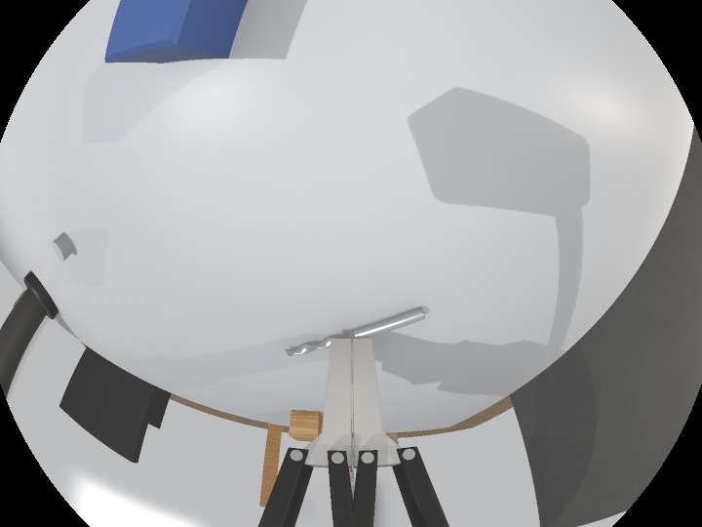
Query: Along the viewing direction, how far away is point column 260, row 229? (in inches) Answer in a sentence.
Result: The scene depth at point column 260, row 229 is 3.2 inches.
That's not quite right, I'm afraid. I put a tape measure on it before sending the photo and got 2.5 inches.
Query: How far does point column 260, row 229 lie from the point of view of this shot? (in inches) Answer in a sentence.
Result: The distance between the lens and point column 260, row 229 is 2.5 inches.
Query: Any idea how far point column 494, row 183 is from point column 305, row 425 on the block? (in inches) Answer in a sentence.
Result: Measured in 3D, the distance from point column 305, row 425 on the block to point column 494, row 183 is 7.9 inches.
